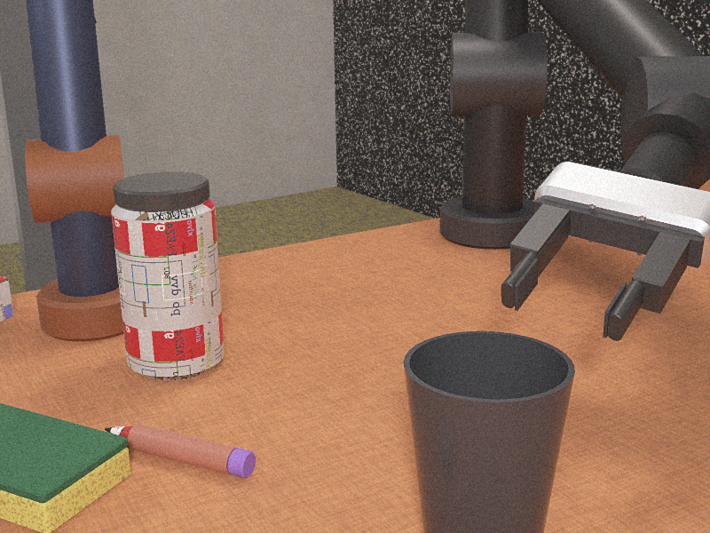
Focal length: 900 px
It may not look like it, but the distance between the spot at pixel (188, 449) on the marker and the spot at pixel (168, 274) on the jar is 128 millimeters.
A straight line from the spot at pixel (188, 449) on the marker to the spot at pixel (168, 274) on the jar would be 128 millimeters long.
